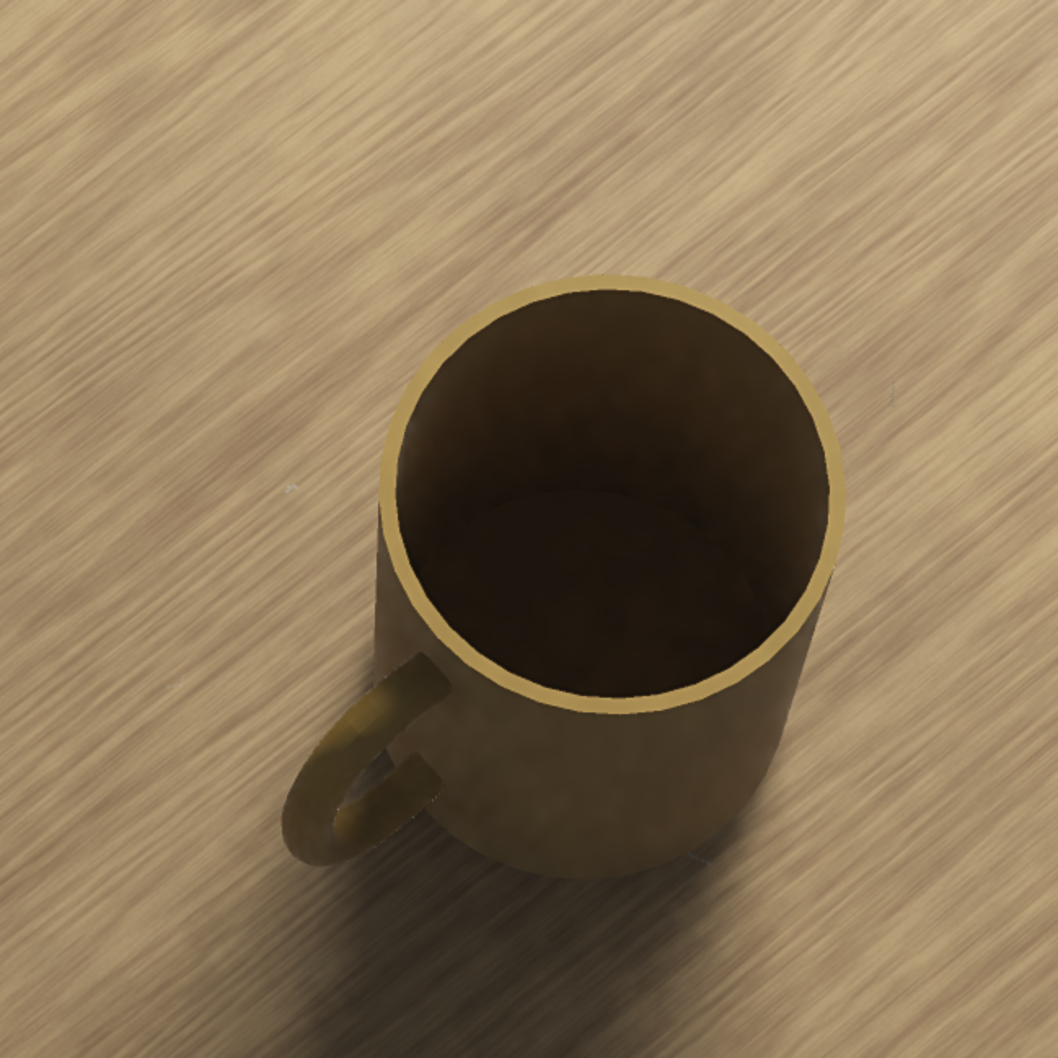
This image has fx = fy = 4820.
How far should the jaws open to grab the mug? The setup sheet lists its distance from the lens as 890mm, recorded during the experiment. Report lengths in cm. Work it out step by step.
Depth: about 89.0 cm (given)
Opposite edges: (377, 542), (804, 661)
Span in the image = sqrt((804 - 377)^2 + (661 - 542)^2) = 443 px
Real span = depth * span in the image / focal length = 89.0 * 443 / 4820 = 8.2 cm
